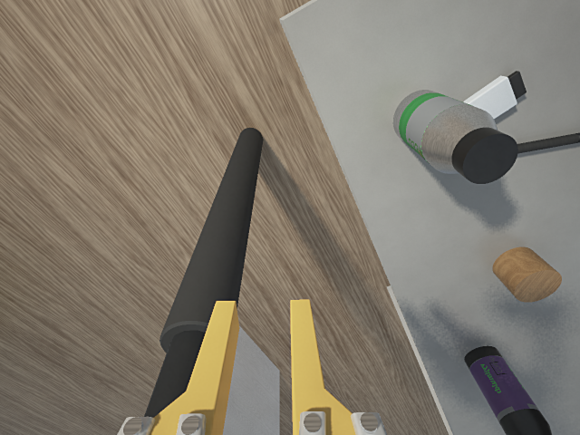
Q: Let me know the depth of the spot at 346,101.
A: Estimated at 24.5 cm.
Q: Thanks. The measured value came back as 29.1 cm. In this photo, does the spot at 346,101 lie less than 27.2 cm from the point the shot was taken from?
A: No
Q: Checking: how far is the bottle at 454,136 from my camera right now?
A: Depth: 21.2 cm.
